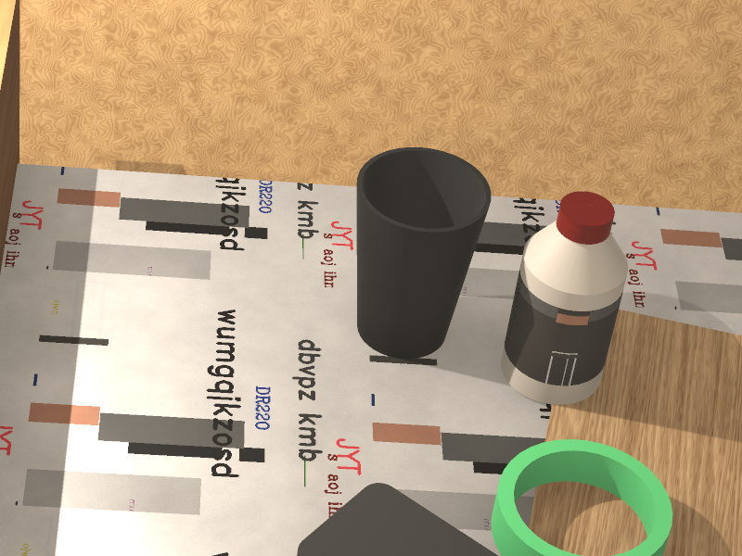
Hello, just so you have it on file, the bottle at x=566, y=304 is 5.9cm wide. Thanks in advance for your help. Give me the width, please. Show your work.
Real span = 5.9 cm (from the question)
So the width is 5.9 cm.
